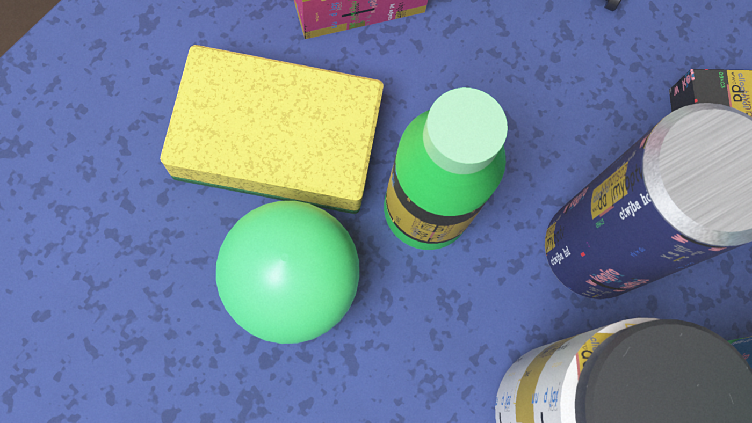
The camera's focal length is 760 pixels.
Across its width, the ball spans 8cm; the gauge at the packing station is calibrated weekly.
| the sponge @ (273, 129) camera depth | 48cm |
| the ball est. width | 8cm |
